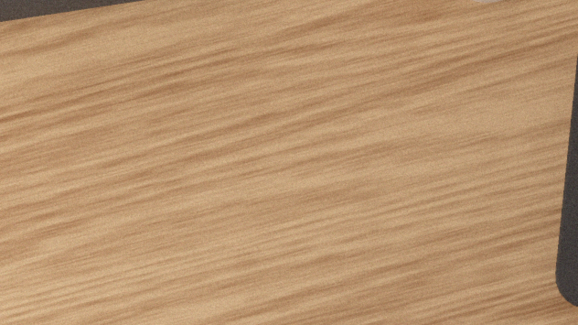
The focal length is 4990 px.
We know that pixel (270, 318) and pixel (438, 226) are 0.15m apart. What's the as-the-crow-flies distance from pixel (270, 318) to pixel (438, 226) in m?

0.15m

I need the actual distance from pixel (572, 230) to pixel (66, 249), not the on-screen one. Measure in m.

roughly 0.4m

